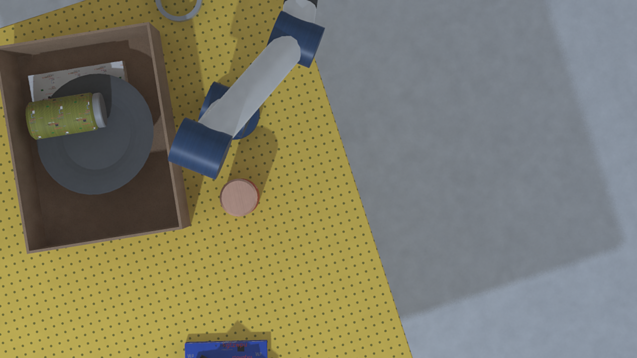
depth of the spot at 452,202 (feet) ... 11.9
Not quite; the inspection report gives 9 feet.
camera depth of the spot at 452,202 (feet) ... 9
